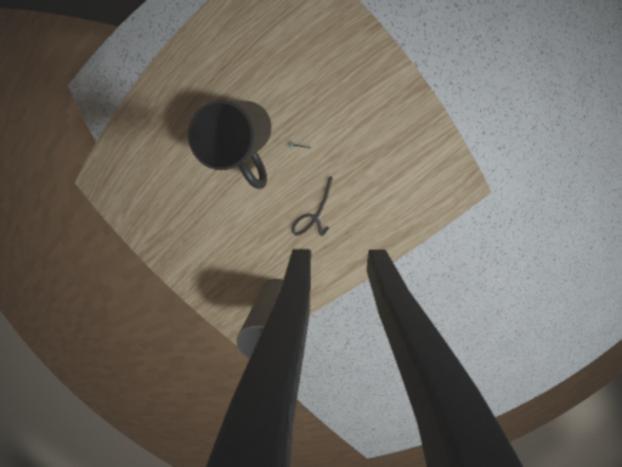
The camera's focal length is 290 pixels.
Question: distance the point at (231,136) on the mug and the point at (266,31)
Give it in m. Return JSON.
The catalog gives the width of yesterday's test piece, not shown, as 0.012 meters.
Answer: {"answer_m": 0.138}

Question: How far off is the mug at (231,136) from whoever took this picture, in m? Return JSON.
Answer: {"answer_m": 0.334}

